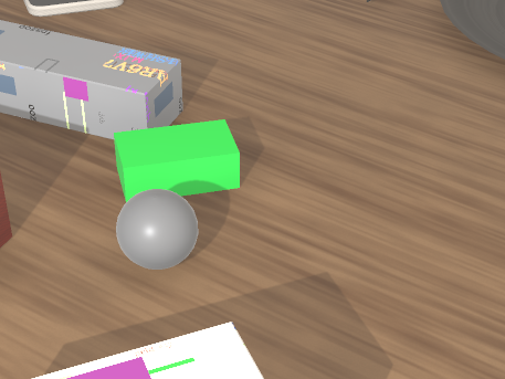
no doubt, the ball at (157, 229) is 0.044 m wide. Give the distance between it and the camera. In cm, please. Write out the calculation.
True size = 4.4 cm (from the question)
Edges: (116, 229), (197, 229)
Size in the image = 197 - 116 = 81 px
Focal length: about 950 px
Distance = focal length * true size / size in the image = 950 * 4.4 / 81 = 51.6 cm
